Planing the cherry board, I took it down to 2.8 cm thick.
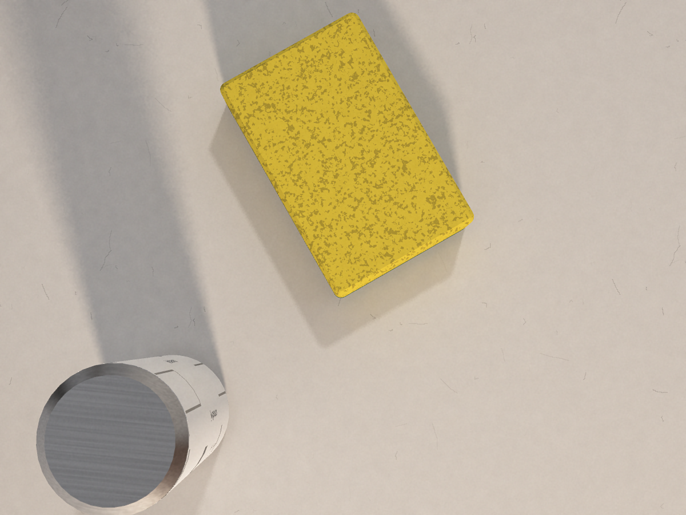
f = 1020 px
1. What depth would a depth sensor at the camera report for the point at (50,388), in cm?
Around 48.4 cm.
